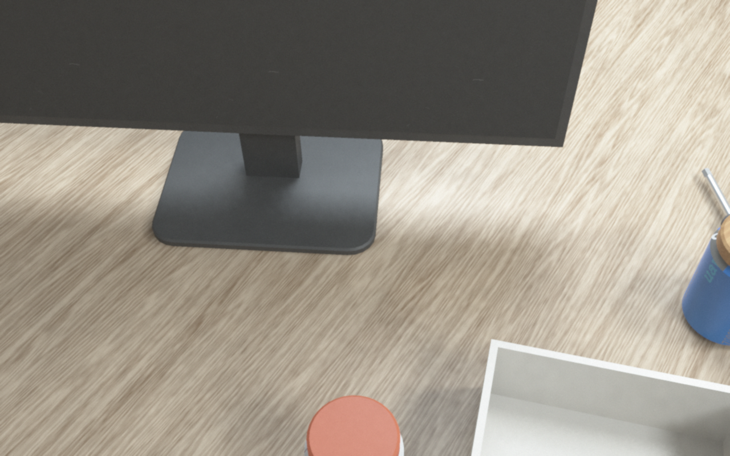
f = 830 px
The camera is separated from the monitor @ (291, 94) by 29.4 inches.
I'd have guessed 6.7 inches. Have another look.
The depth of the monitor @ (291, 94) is 29.4 inches.
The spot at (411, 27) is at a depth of 26.8 inches.
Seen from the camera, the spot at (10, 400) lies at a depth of 27.4 inches.
